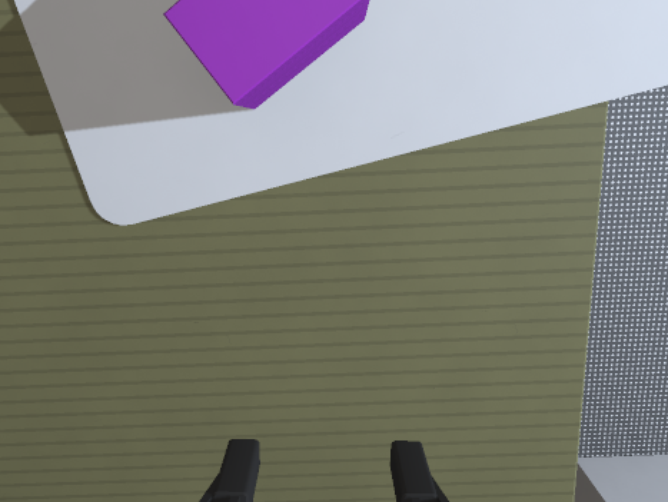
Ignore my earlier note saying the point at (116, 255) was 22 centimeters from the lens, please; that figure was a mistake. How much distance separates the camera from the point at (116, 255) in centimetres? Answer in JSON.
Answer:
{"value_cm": 27.5}
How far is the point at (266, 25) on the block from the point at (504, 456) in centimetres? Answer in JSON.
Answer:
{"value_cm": 28.5}
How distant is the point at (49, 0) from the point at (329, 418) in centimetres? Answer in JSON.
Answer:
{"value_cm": 27.8}
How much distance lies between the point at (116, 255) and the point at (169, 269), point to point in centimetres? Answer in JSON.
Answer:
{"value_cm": 3.1}
